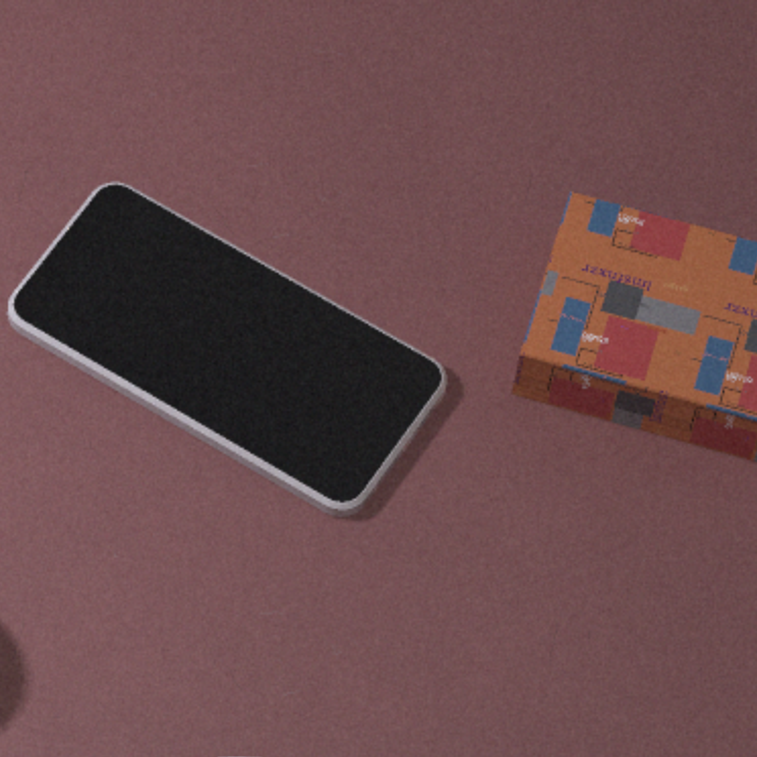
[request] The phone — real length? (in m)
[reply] 0.15 m or so.
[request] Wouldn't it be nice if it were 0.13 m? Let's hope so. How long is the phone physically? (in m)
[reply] Somewhere around 0.15 m.
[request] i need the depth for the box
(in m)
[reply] Roughly 1.53 m.
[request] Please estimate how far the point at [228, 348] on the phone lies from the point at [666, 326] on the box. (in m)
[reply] The distance is about 0.15 m.
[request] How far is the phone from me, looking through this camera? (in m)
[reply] That's 1.55 m.
